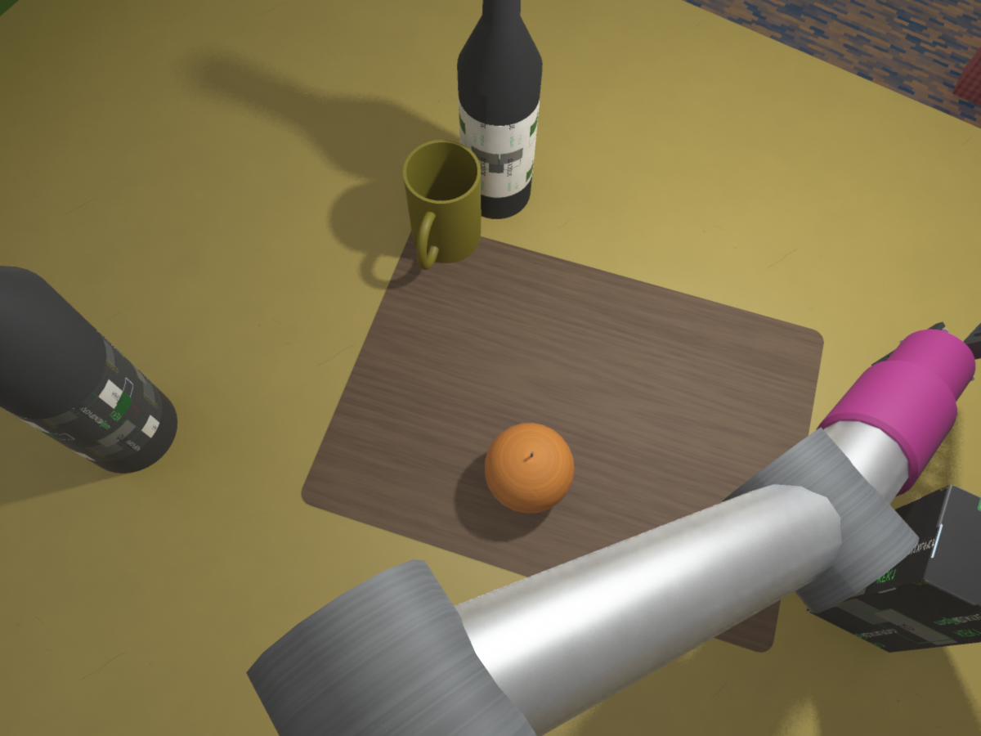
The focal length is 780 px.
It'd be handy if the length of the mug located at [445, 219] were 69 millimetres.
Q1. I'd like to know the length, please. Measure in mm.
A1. About 125 millimetres.

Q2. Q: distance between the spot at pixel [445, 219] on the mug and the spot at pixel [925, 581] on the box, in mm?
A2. About 494 millimetres.

